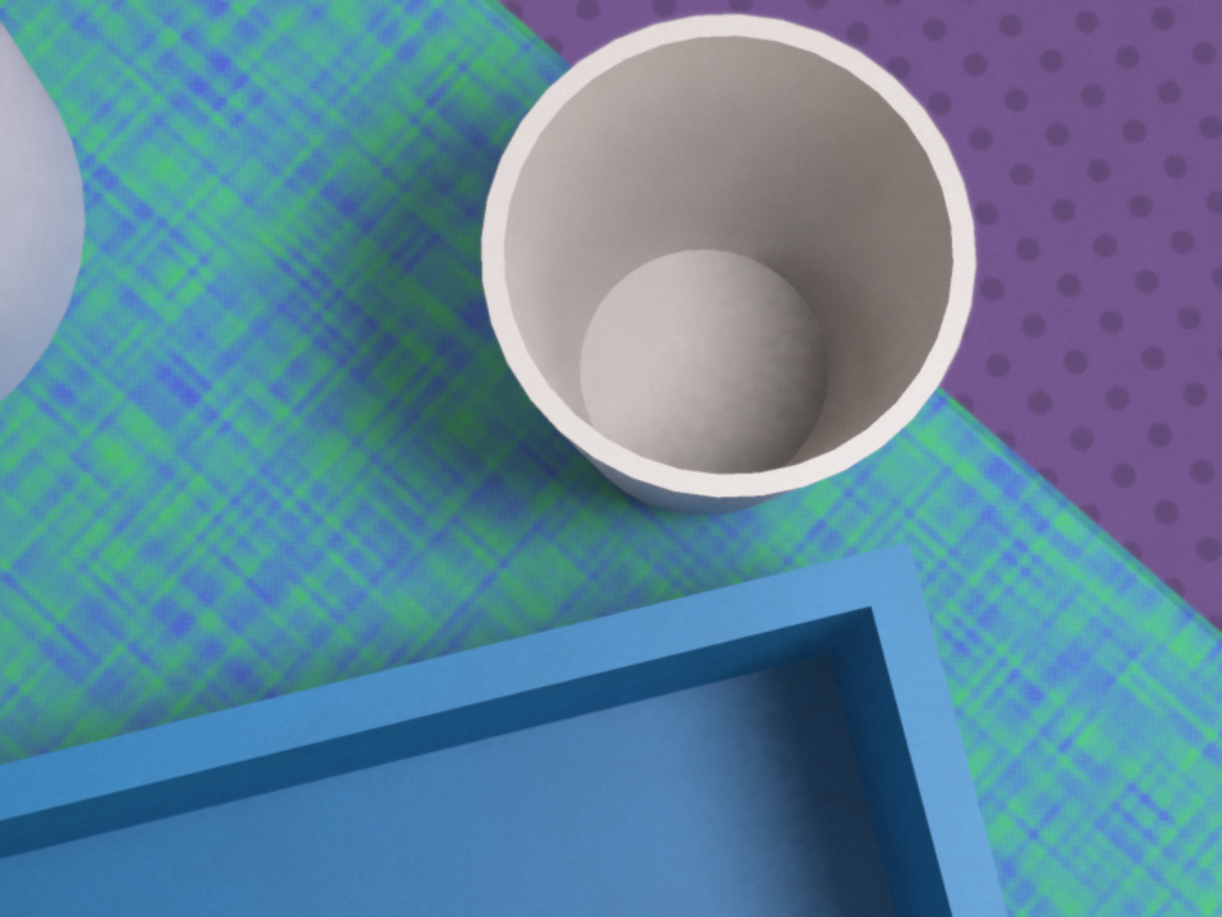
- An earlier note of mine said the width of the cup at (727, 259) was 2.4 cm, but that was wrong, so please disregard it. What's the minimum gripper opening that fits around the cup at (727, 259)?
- About 6.6 cm.
